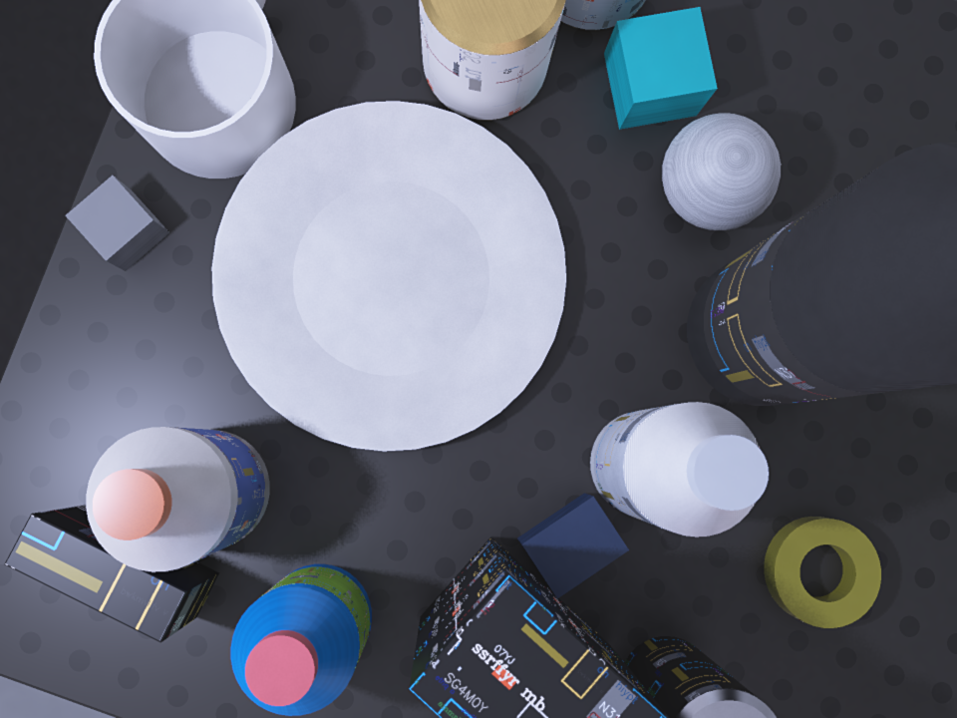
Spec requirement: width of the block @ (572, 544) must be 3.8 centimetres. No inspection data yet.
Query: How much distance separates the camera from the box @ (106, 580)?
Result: 50.6 centimetres
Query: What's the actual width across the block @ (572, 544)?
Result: 4.6 centimetres
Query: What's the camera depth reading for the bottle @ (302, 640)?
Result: 44.9 centimetres
